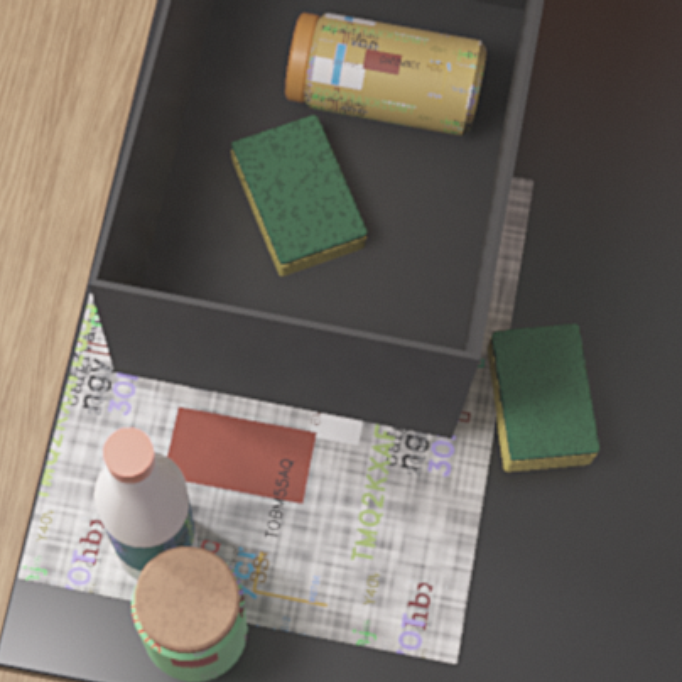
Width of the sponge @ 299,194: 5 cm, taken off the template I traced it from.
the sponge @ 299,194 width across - 5 cm
